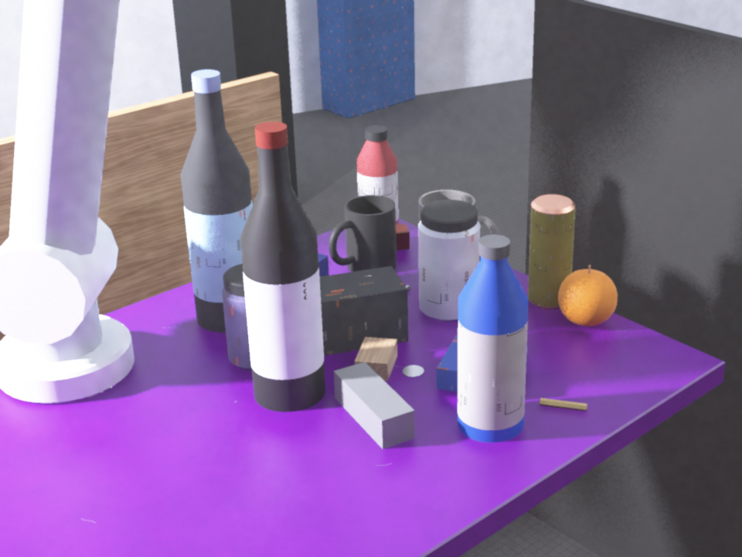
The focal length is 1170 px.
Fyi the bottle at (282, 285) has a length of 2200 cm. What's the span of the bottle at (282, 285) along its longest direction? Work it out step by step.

2200 cm can't be right, so I'll go by the picture.
Depth ≈ 116.9 cm
Edges: (268, 122), (293, 410)
Apparent size = √((293 - 268)² + (410 - 122)²) = 289 px
Real size = depth · apparent size / focal length = 116.9 · 289 / 1170 = 28.9 cm
